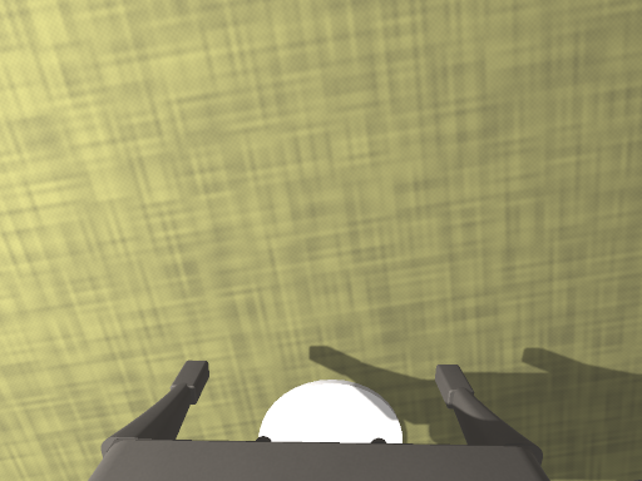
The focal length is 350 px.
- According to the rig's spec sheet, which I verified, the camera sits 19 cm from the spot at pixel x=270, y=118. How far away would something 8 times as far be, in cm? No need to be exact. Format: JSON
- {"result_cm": 152}
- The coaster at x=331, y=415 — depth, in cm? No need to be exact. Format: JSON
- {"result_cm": 24}
